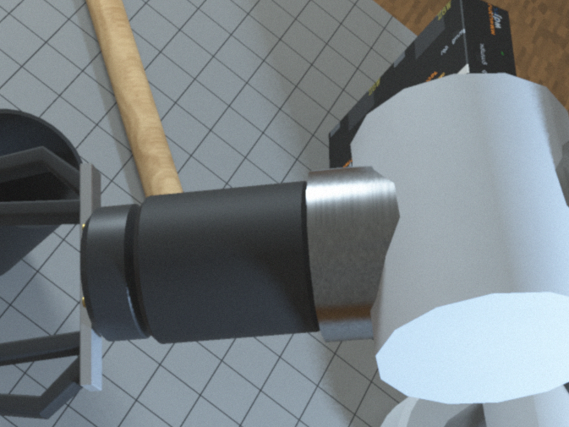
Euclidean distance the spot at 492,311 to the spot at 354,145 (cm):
12
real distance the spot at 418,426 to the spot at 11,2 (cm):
40
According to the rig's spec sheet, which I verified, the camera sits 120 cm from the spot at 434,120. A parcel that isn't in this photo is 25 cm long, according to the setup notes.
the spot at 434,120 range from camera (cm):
120
